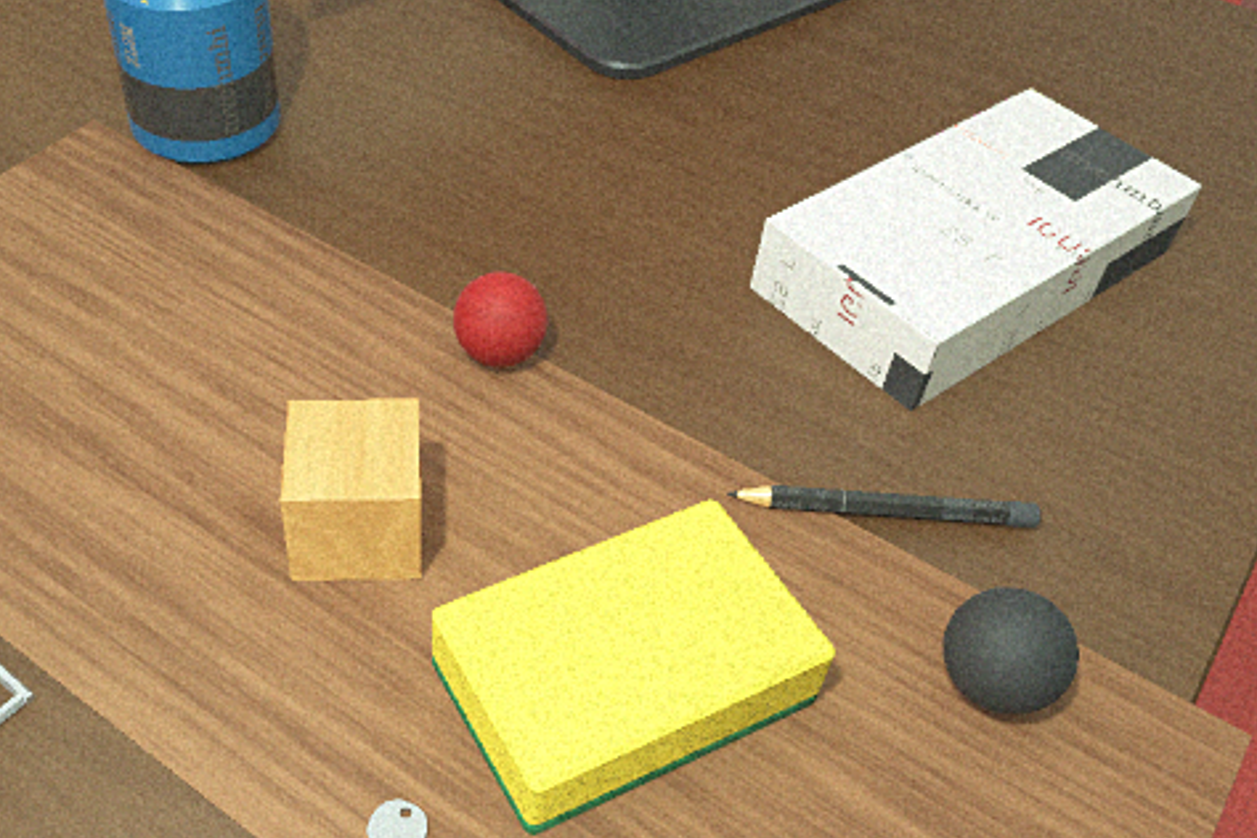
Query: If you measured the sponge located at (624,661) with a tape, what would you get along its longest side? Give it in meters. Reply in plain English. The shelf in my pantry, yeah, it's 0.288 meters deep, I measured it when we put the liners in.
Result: Roughly 0.116 meters at its longest.
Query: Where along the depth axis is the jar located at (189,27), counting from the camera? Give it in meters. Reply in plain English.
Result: About 0.58 meters from the camera.
